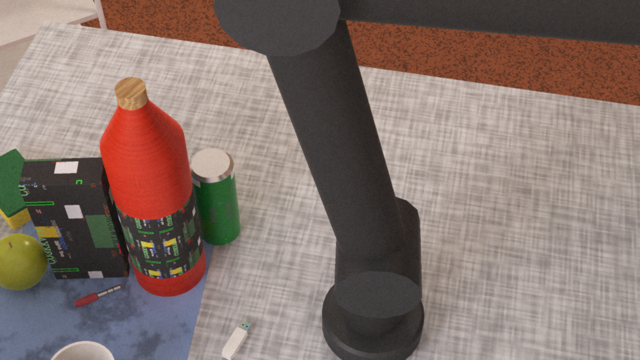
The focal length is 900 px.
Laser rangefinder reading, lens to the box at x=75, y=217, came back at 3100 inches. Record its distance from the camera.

About 39.6 inches, going by the photo. Is 3100 inches a typo?

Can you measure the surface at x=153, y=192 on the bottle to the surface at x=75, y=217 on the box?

5 inches

